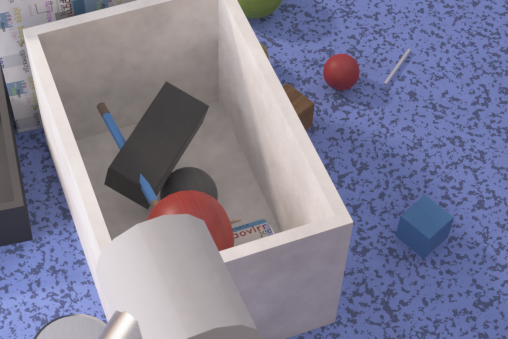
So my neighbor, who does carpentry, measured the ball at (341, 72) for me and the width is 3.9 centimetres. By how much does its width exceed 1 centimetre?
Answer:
2.9 centimetres.
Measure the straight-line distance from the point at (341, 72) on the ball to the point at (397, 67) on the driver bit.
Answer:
8.1 centimetres.
